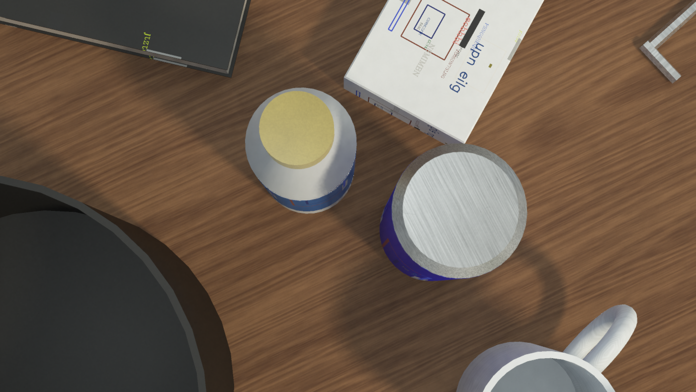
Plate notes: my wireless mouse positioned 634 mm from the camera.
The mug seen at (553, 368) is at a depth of 490 mm.
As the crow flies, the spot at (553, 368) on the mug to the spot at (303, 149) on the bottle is 198 mm.
